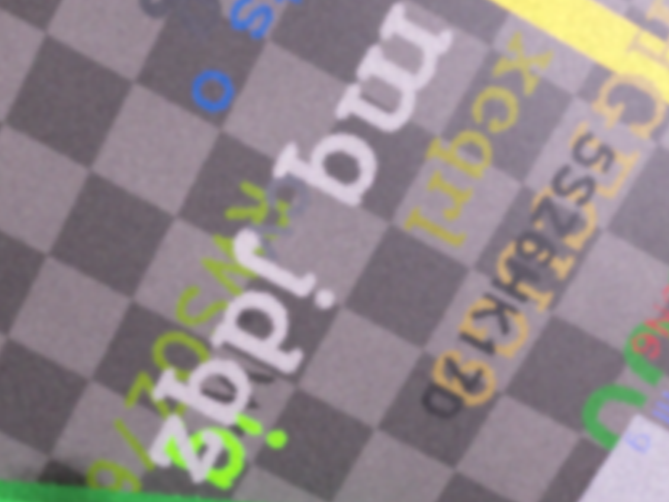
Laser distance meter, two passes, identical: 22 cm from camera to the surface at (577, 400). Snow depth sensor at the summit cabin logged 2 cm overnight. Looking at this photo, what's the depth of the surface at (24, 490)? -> The camera is 20.8 cm from the surface at (24, 490).
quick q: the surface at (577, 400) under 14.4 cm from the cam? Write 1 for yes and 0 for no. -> 0
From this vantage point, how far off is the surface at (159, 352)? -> 21.2 cm from the camera.
